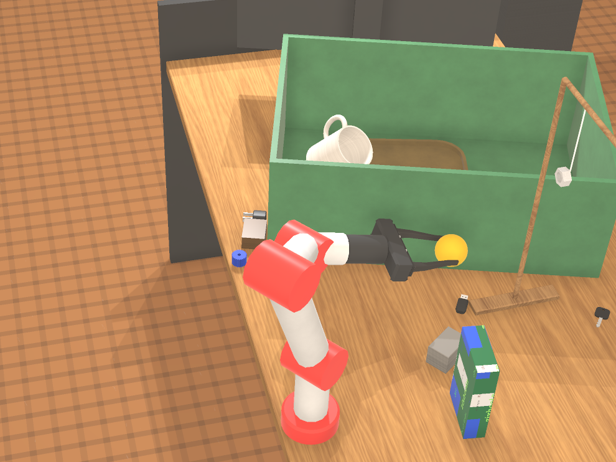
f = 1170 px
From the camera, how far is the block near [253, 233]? The block near [253, 233] sits 2.12m from the camera.
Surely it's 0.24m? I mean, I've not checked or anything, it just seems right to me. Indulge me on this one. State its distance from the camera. Along the camera's viewing axis, the block near [253, 233] is 2.12m out.
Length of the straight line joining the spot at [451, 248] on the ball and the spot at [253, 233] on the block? A string stretched from the spot at [451, 248] on the ball to the spot at [253, 233] on the block would measure 0.37m.
